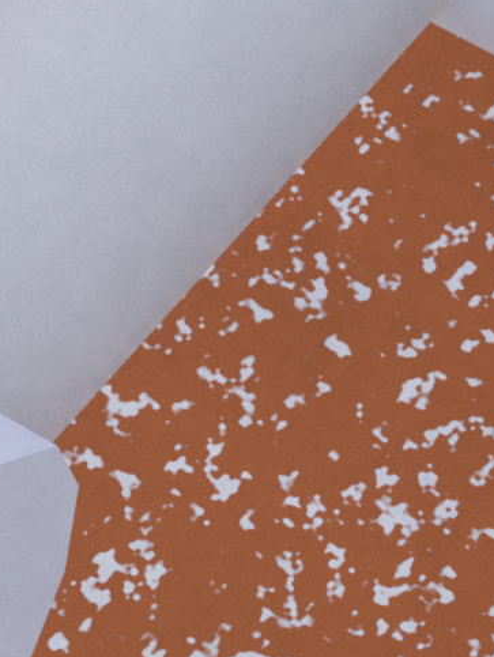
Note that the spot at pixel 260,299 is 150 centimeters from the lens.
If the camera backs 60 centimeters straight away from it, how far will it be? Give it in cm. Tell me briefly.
That would be 210 centimeters.

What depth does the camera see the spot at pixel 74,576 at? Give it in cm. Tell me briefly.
144.3 centimeters from the camera.

